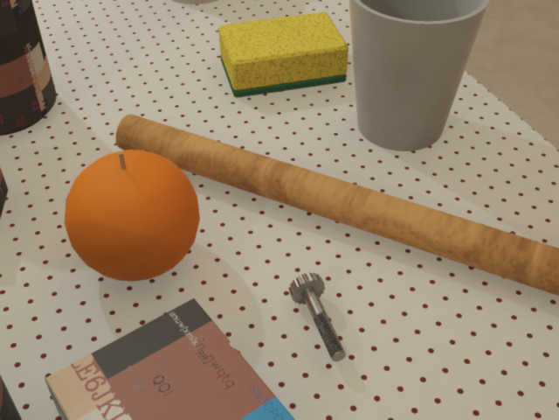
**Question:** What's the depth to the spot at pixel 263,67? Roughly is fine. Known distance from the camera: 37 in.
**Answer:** 37 in, as you mentioned.

